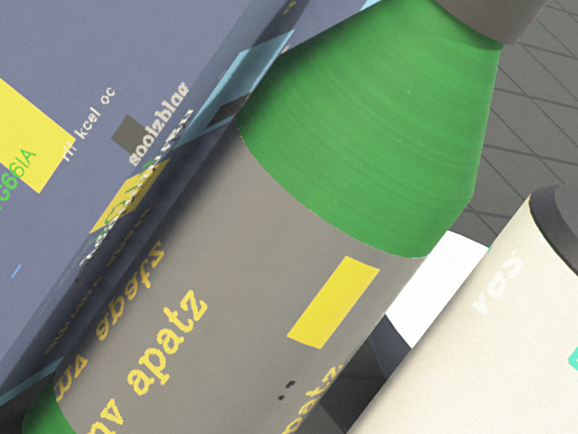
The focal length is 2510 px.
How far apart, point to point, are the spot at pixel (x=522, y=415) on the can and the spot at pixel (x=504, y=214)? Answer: Looks like 398 millimeters.
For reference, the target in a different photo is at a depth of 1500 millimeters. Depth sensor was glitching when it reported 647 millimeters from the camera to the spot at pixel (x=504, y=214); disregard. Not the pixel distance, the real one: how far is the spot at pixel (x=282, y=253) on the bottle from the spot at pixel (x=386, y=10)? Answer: The distance is about 60 millimeters.
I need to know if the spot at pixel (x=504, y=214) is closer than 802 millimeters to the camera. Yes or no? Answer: no
